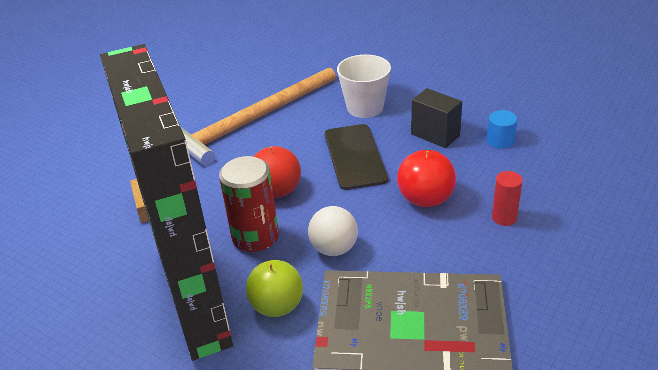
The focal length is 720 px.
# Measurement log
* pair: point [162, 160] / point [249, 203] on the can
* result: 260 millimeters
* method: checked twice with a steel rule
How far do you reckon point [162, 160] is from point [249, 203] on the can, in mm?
260 millimeters.

